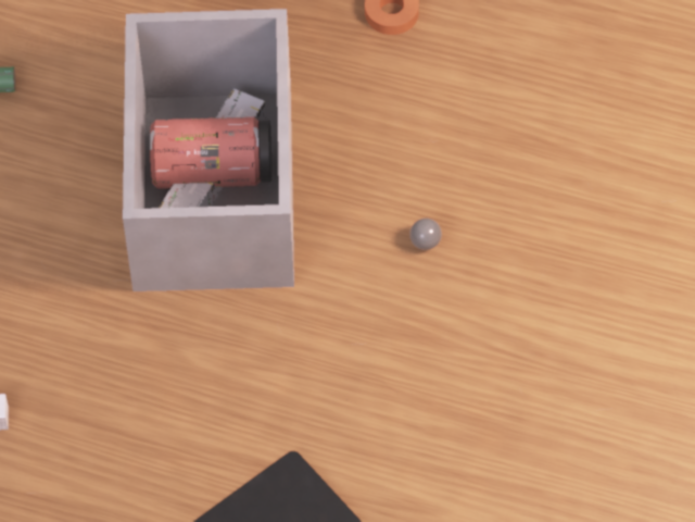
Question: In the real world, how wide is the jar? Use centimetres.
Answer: 8

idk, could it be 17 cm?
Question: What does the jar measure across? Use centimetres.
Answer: 8

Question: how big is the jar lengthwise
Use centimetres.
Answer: 15

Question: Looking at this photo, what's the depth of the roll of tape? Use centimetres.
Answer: 407

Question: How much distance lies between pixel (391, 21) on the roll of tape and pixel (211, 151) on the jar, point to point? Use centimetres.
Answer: 34

